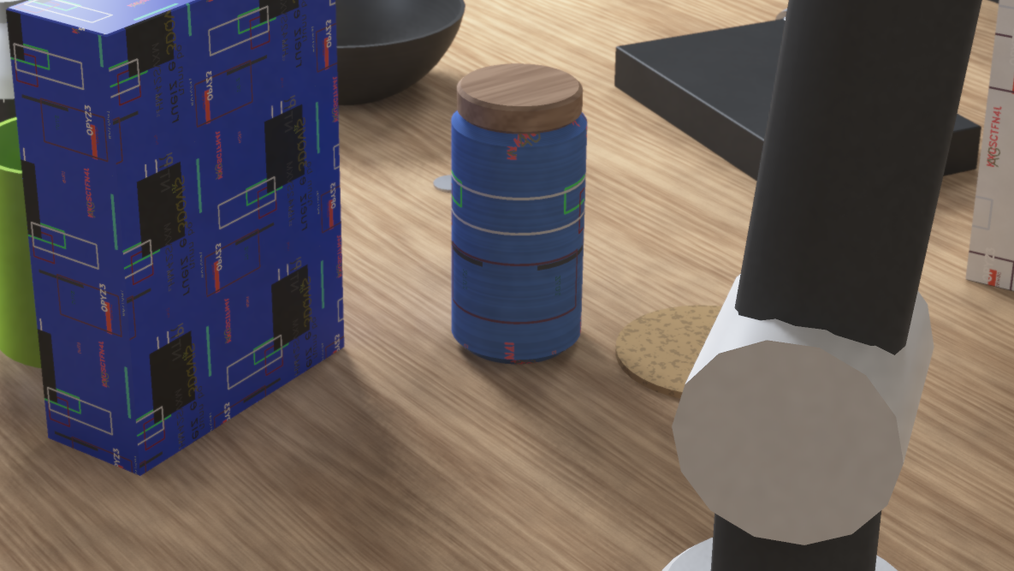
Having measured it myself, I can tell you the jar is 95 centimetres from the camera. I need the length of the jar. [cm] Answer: ~14.5 centimetres
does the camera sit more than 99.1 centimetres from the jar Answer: no
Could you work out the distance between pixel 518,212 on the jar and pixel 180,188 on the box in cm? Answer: ~16.6 centimetres
